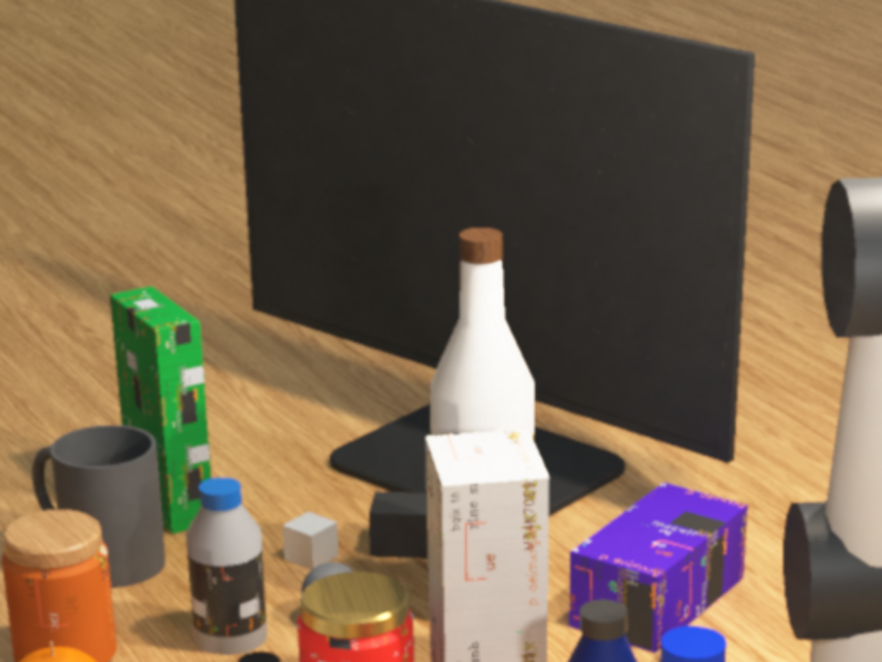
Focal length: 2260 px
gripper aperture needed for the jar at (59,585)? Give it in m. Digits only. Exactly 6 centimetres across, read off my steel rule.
0.06
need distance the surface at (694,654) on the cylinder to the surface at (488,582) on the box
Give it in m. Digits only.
0.16
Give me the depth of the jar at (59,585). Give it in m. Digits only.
1.31
